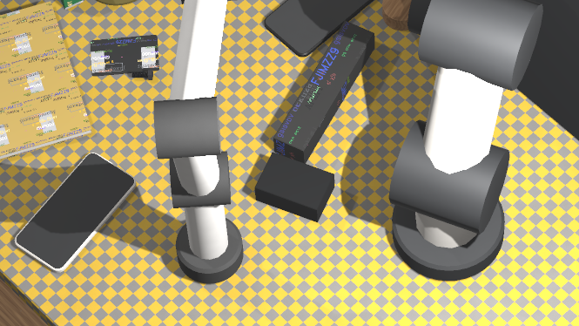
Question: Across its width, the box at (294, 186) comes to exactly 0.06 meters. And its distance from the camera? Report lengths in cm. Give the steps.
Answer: Physical span: about 6.0 cm (from the question)
Edges: (286, 210), (303, 163)
Apparent span = sqrt((303 - 286)^2 + (210 - 163)^2) = 50 px
Focal length: about 2690 px
Distance = focal length * physical span / apparent span = 2690 * 6.0 / 50 = 322.8 cm
